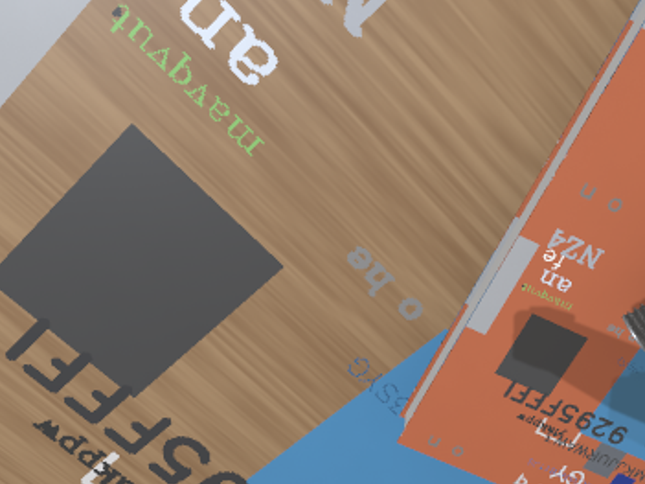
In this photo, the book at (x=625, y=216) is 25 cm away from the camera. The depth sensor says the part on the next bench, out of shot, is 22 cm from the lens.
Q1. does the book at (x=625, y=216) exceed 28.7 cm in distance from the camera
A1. No

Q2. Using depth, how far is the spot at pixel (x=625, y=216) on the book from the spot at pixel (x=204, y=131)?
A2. Approximately 14.7 cm

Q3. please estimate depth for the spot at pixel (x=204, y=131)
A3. Approximately 28.1 cm

